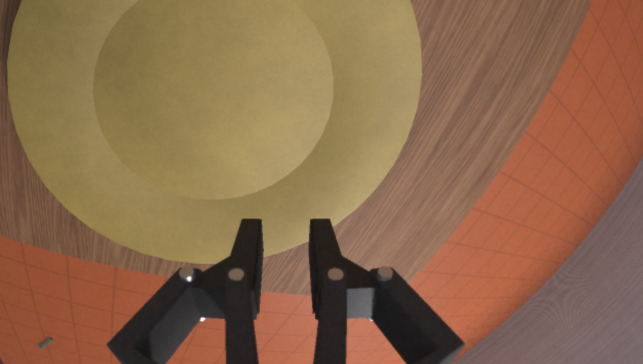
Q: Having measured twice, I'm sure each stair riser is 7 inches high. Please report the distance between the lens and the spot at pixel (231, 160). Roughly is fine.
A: Approx. 8 inches
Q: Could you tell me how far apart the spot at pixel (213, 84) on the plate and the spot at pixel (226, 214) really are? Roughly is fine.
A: Approx. 4 inches
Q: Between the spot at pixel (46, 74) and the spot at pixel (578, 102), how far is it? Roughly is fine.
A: Approx. 17 inches
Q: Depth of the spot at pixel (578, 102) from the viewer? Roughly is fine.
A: Approx. 10 inches
